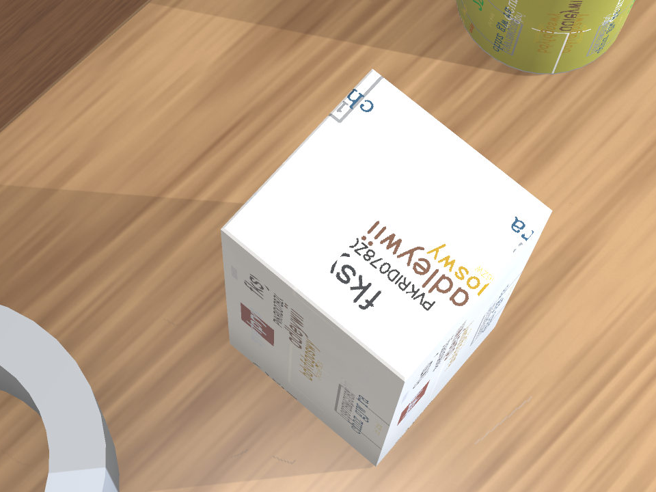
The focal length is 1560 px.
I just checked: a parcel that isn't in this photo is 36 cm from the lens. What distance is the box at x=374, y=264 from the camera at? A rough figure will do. The depth is 43 cm.
